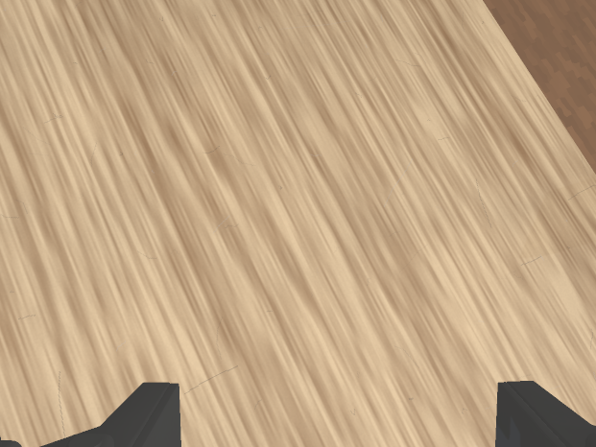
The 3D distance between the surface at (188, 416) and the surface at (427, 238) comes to 10.7 centimetres.
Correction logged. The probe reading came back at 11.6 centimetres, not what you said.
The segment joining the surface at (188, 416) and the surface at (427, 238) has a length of 11.6 centimetres.
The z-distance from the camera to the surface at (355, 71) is 23 centimetres.
